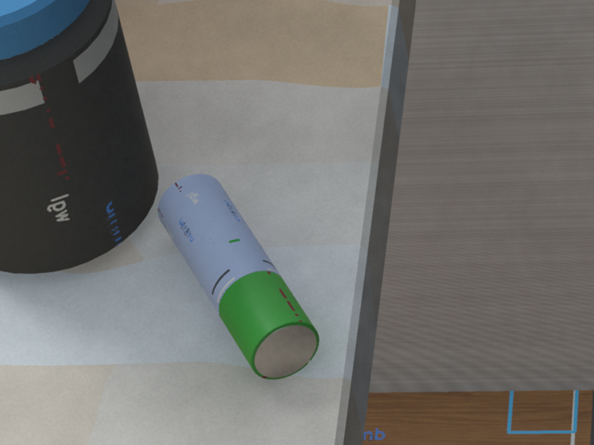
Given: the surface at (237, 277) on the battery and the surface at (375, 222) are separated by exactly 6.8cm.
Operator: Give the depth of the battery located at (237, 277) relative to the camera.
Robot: Approx. 84.6cm
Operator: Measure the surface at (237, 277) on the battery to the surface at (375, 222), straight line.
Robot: 6.8cm
